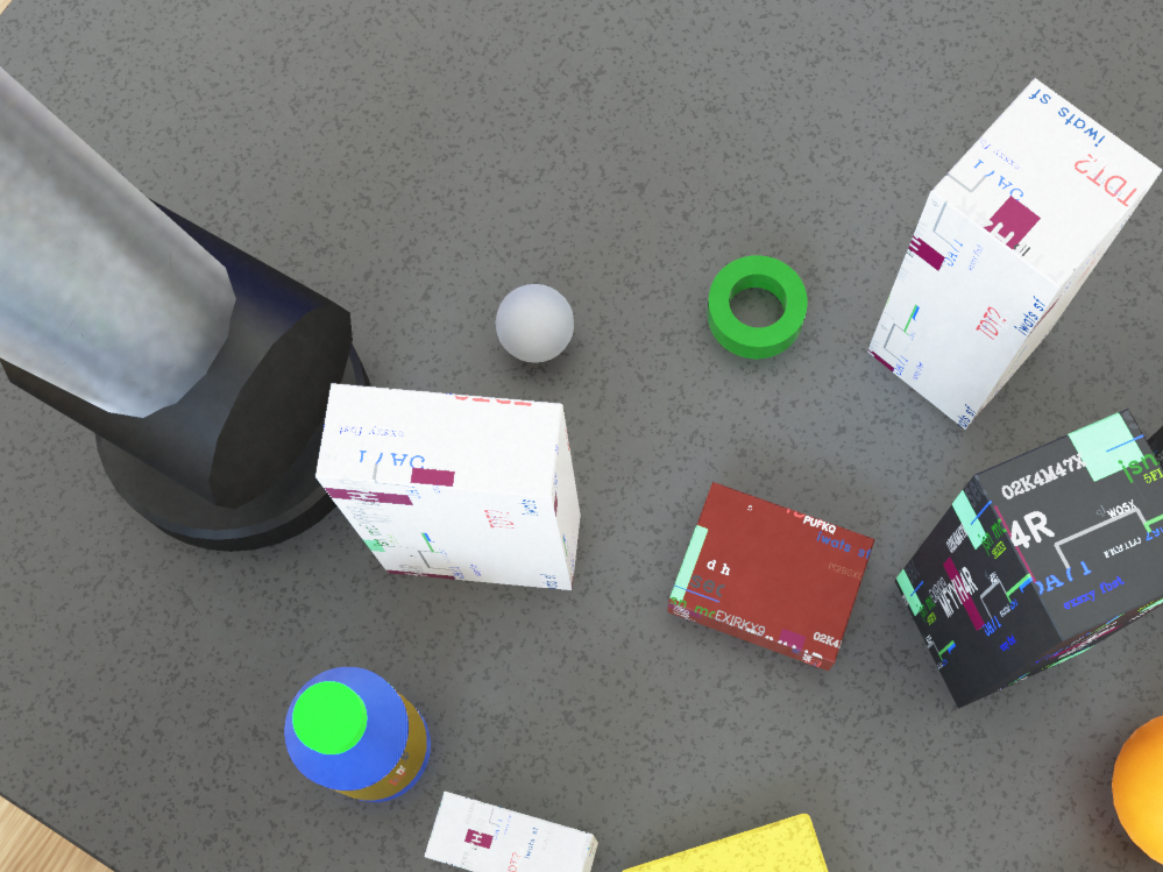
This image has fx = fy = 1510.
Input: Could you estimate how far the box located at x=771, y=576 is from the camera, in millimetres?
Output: 770mm.
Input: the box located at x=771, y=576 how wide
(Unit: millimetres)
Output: 88mm.
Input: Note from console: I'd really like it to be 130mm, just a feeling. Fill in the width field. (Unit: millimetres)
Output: 88mm.
